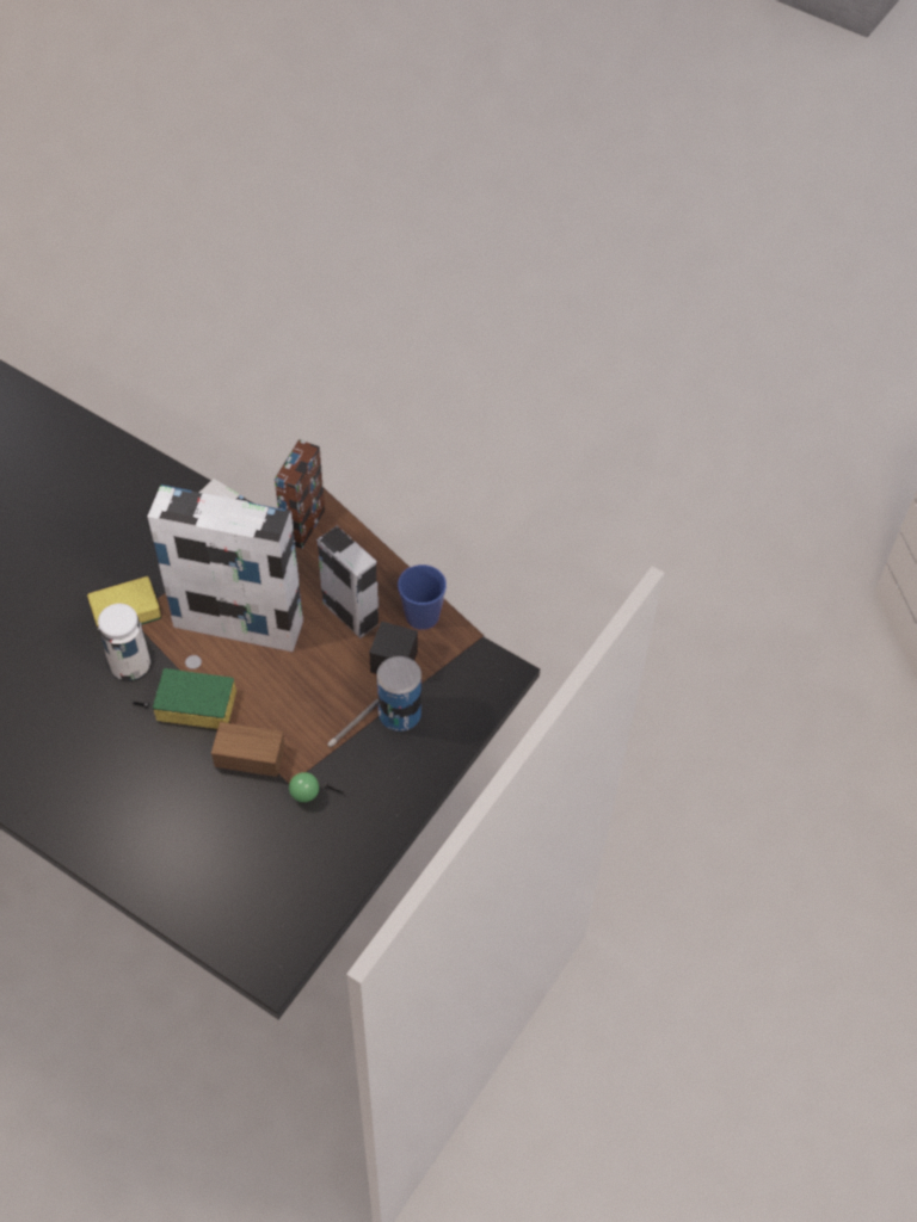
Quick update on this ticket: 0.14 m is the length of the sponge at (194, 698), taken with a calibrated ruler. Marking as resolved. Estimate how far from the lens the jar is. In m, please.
around 2.97 m
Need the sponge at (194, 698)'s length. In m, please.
0.14 m
